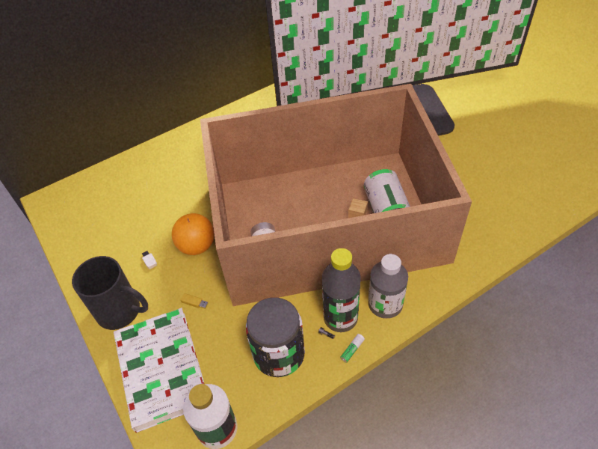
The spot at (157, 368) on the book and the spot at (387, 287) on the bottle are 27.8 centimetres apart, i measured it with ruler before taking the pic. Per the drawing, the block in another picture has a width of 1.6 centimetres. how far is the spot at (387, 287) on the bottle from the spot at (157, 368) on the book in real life 27.8 centimetres
